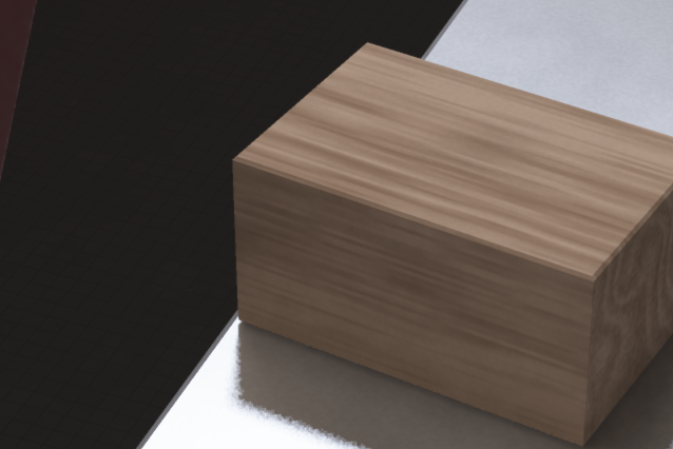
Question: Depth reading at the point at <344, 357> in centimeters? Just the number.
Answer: 38.6

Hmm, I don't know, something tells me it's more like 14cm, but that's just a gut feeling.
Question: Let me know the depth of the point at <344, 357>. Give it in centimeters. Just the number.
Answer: 38.6

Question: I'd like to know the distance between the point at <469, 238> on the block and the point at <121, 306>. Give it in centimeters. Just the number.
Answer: 132.6

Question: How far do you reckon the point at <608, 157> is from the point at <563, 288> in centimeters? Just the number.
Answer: 3

